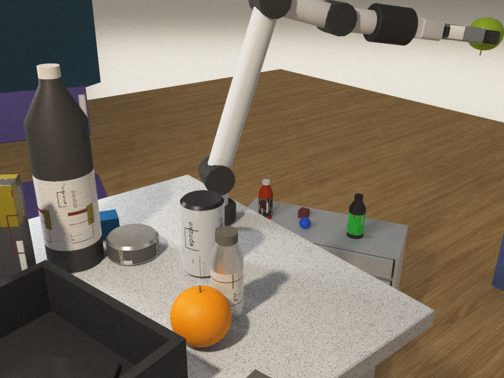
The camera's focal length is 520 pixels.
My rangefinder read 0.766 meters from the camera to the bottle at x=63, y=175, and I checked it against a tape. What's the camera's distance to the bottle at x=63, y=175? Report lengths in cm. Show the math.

Depth ~ 76.6 cm (given)
There's nothing to calculate: the depth is 76.6 cm.
